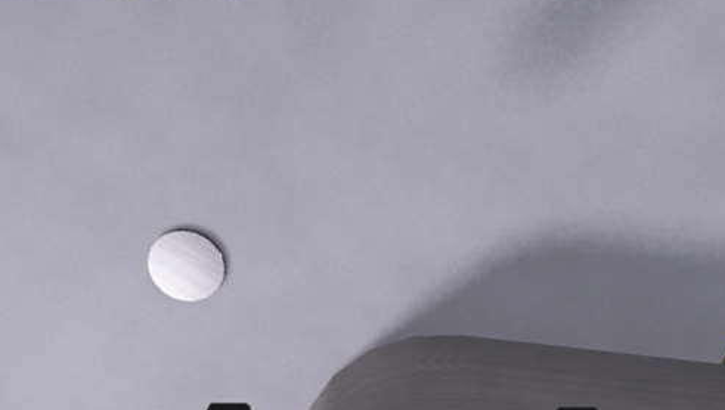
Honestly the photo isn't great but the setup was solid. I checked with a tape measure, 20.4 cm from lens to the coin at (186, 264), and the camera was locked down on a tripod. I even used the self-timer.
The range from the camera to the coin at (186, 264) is 20.4 cm.
